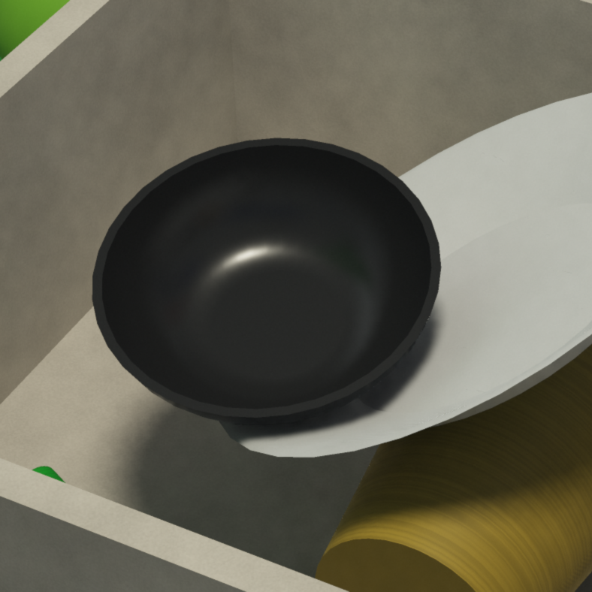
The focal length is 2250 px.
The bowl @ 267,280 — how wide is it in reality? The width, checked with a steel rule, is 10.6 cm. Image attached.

10.6 cm

